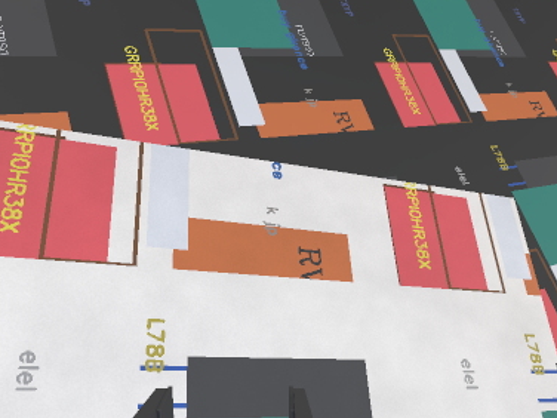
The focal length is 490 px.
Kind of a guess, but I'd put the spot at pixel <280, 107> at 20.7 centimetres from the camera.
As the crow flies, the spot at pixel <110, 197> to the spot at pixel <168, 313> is 5.7 centimetres.
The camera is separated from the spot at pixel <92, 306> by 19 centimetres.
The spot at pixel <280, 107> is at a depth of 27.4 centimetres.
